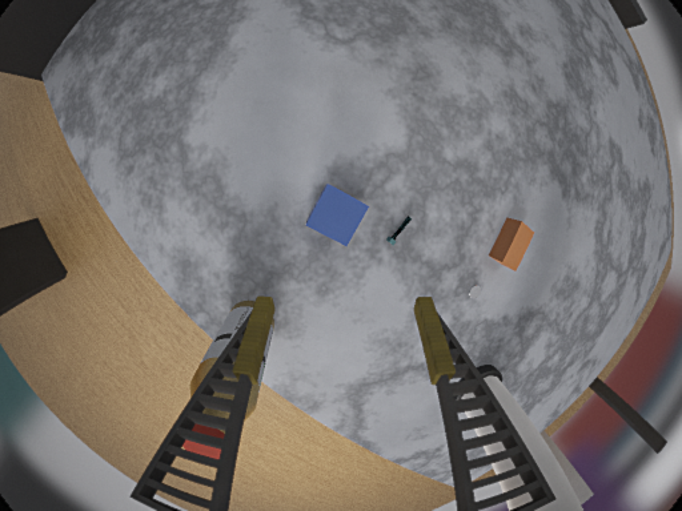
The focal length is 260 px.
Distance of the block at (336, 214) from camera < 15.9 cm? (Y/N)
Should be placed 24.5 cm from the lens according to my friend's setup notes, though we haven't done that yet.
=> N
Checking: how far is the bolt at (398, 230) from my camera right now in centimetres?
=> Around 25.7 cm
